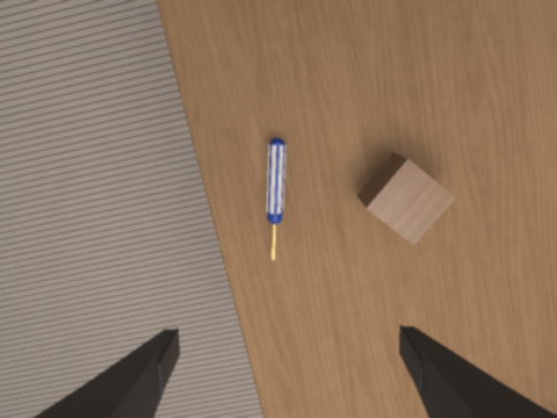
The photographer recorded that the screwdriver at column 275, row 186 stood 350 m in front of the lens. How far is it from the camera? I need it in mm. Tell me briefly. Roughly 349 mm. The 350 m figure must have the wrong number or unit.
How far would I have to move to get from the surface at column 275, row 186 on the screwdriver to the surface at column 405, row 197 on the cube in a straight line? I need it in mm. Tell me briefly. ~99 mm
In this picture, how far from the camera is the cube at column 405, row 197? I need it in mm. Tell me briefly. 316 mm or so.
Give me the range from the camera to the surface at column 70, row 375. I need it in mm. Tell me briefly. Around 1159 mm.
